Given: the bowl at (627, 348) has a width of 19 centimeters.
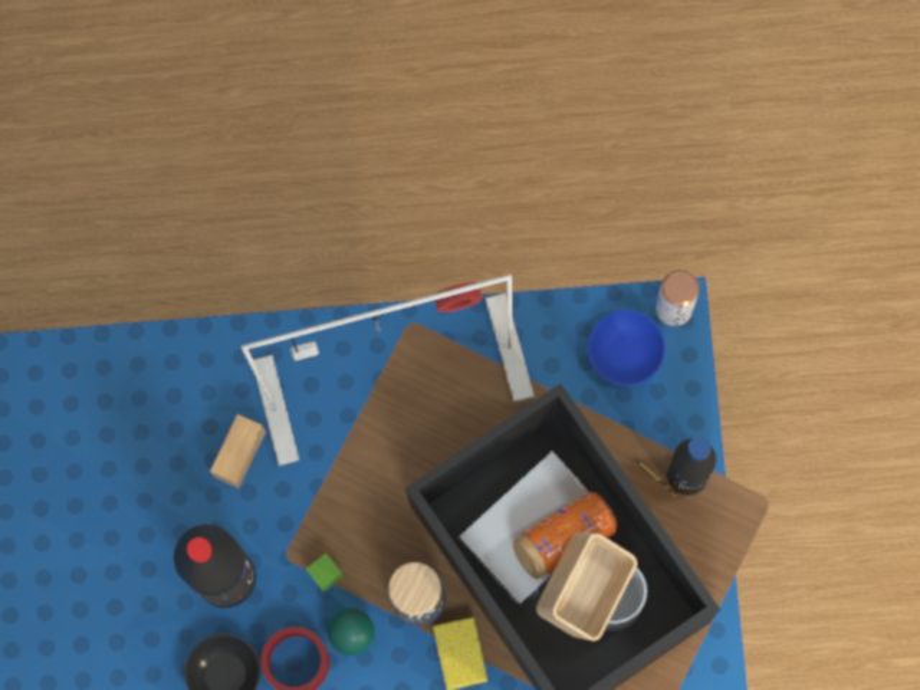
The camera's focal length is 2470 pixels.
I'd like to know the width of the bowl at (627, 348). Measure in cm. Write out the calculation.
Physical span ~ 19.0 cm (given)
No estimate is needed, so the answer is 19.0 cm.
